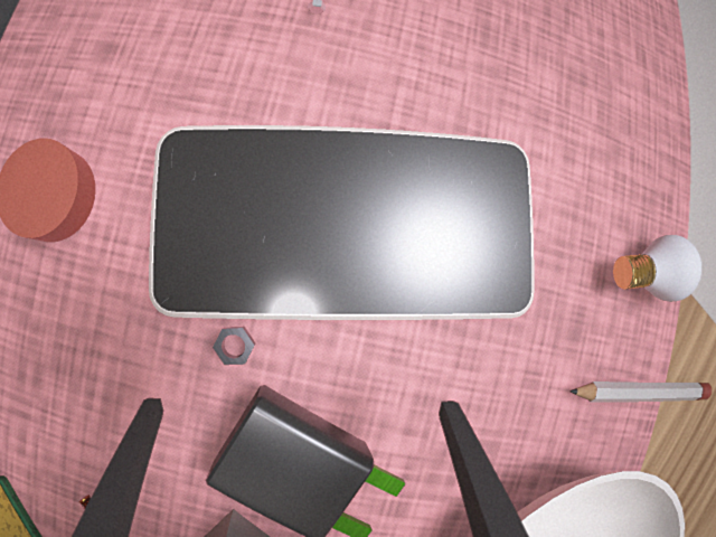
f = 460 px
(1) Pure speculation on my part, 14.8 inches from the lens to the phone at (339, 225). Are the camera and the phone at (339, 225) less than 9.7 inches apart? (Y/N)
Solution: Y
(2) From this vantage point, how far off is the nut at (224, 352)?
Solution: 6 inches
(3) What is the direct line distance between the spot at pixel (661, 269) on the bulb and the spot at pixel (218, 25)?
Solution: 8.2 inches
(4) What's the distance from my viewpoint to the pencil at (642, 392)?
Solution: 6.9 inches
